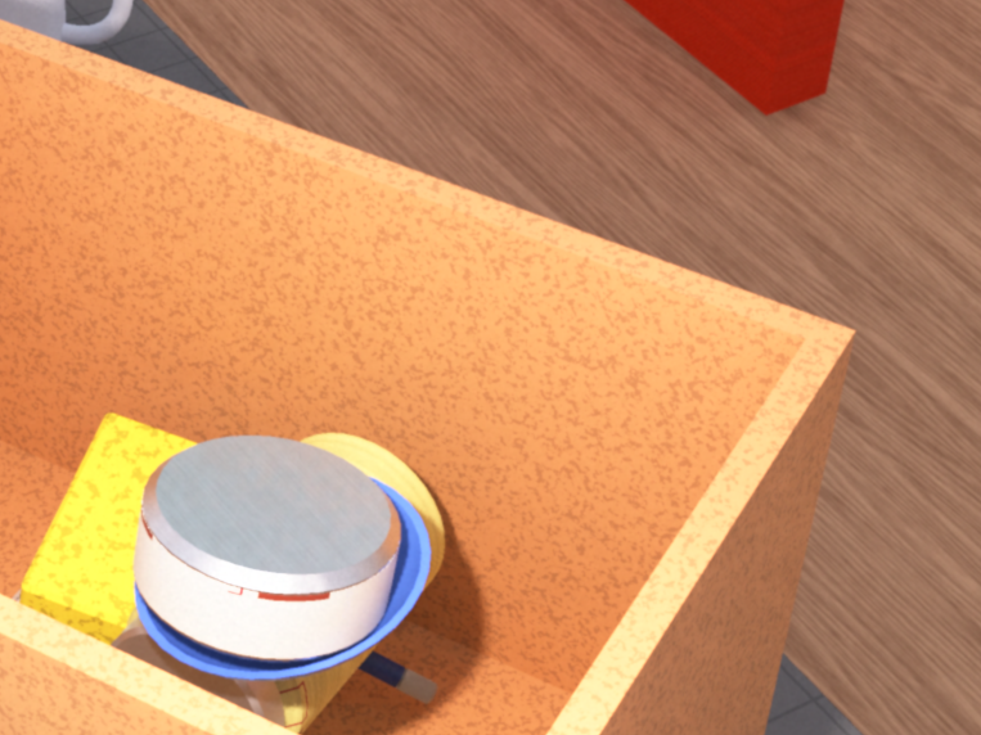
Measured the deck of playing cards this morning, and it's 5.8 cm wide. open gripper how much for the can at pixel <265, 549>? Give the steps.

Distance from the camera ≈ 82.6 cm
Endpoints: (138, 530), (394, 567)
Span in pixels = √((394 − 138)² + (567 − 530)²) = 259 px
Focal length ≈ 2590 px
True span = distance from the camera × span in pixels ÷ focal length = 82.6 × 259 ÷ 2590 = 8.3 cm
